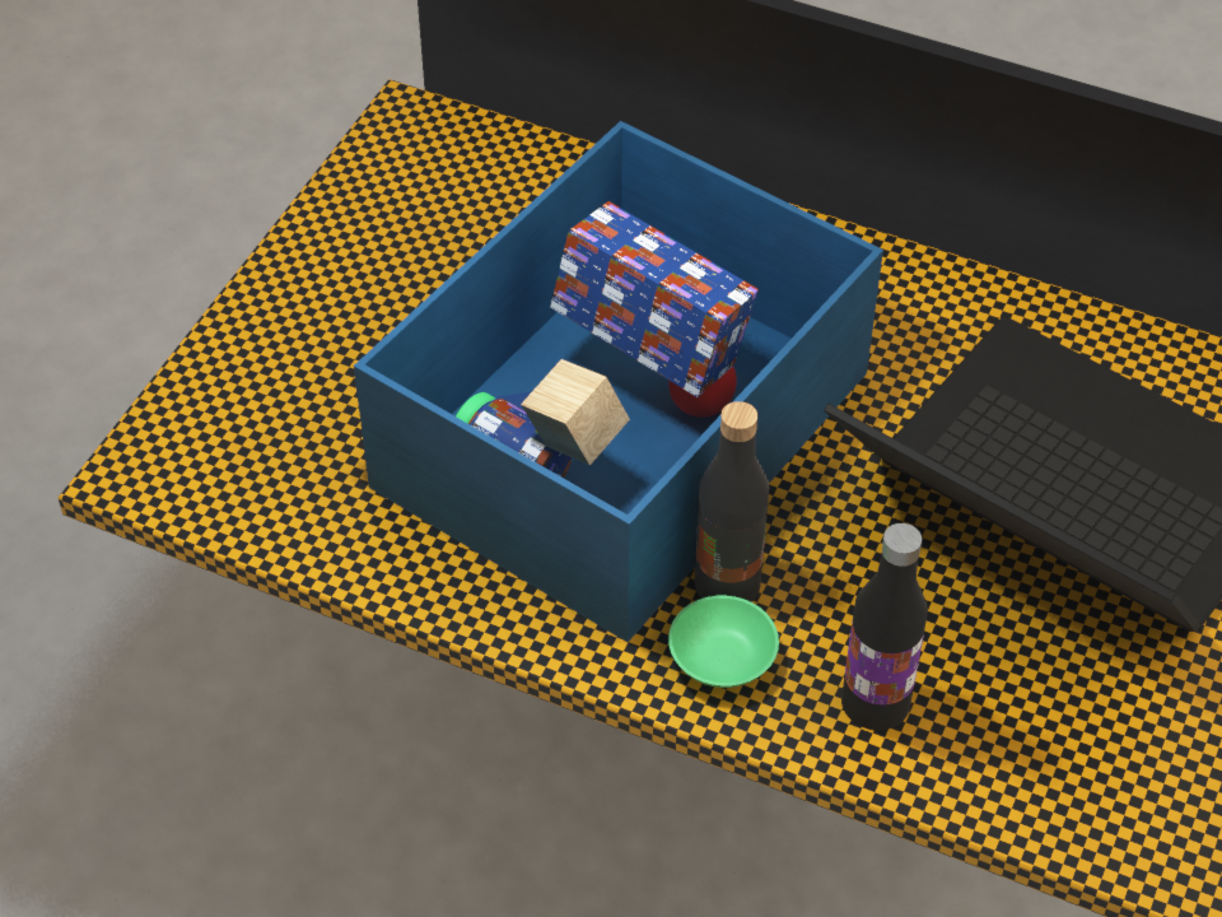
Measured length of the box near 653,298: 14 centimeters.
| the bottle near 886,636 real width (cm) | 4 |
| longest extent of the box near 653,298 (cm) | 14 |
